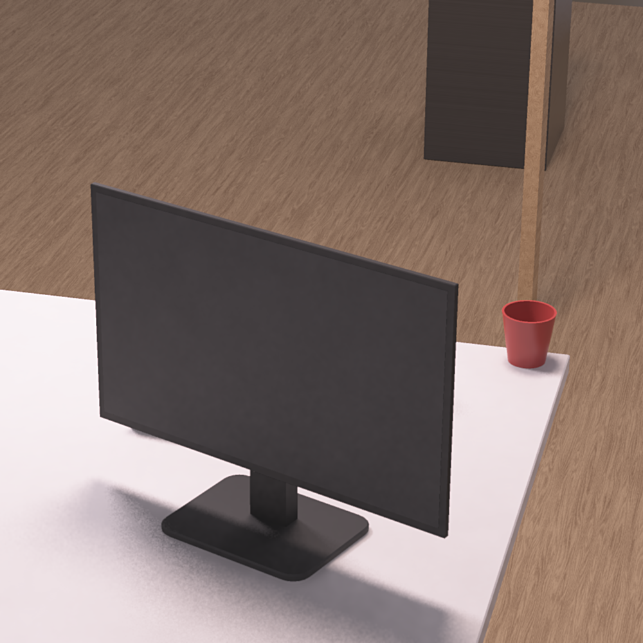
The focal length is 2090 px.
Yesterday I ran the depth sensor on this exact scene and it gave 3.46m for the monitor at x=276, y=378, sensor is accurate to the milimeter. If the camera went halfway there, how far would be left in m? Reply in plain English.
That comes to 1.73m.
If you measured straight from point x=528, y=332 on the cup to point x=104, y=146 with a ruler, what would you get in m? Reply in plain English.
4.37m
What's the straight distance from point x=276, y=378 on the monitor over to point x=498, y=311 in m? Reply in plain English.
Straight line: 3.49m.
